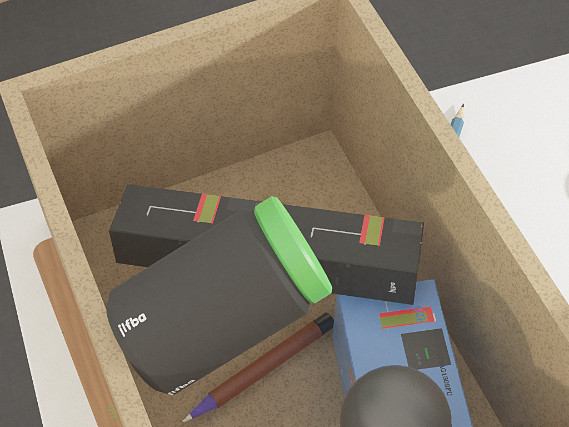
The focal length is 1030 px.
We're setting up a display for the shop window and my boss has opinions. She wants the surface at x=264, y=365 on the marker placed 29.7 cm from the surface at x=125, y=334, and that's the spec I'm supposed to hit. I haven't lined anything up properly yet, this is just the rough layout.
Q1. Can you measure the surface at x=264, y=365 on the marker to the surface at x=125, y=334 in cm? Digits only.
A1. 19.1

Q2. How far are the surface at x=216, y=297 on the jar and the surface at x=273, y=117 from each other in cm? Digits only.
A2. 28.5

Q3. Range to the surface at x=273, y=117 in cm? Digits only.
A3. 82.8

